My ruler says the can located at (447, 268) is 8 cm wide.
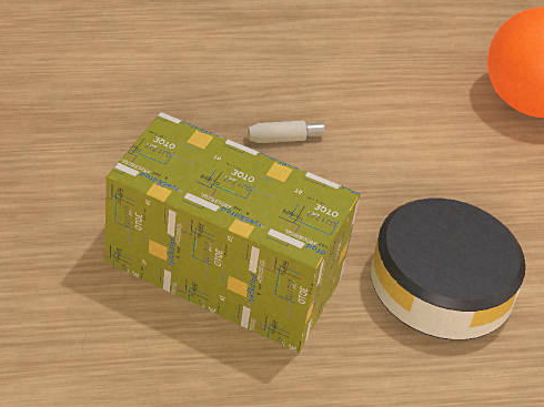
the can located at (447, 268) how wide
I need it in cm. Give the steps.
Real size = 8.0 cm (as stated)
No estimate is needed, so the answer is 8.0 cm.
